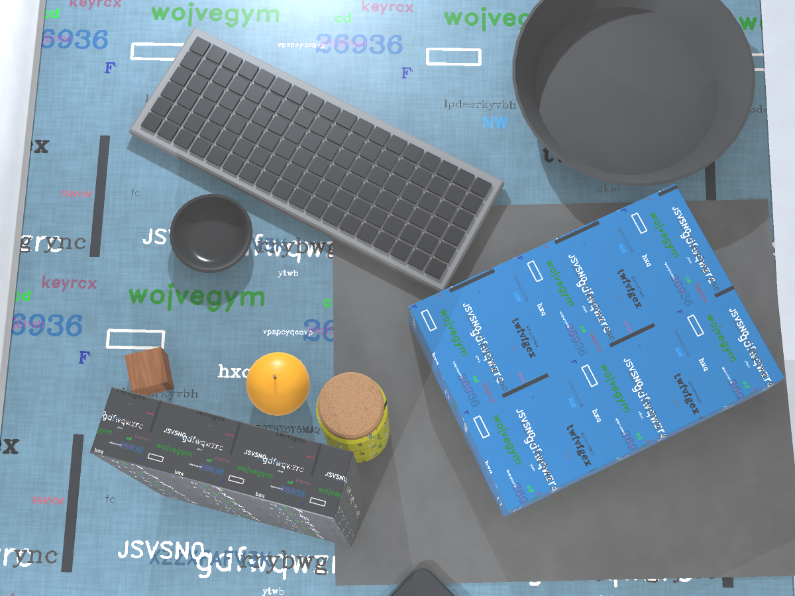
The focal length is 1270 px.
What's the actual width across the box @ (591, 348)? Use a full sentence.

For the box @ (591, 348), the width is 28.5 cm.

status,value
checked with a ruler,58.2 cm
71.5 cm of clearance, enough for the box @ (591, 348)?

Yes.

